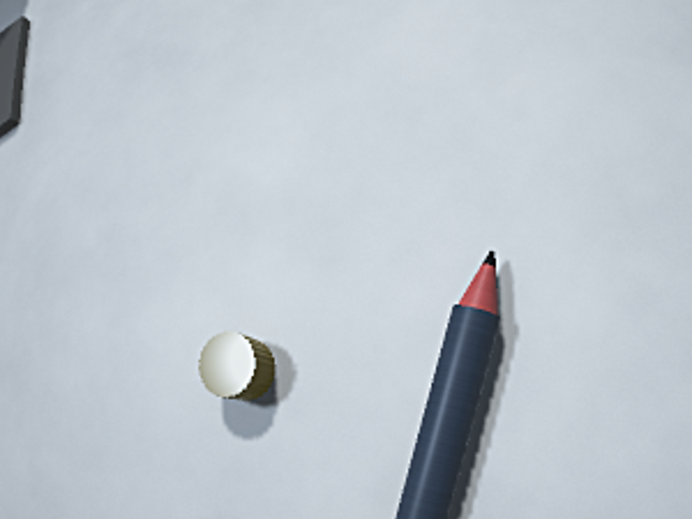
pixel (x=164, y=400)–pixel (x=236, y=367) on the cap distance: 5.3cm
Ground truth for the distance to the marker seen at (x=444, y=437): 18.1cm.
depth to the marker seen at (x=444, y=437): 18.1cm
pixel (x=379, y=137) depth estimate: 24cm
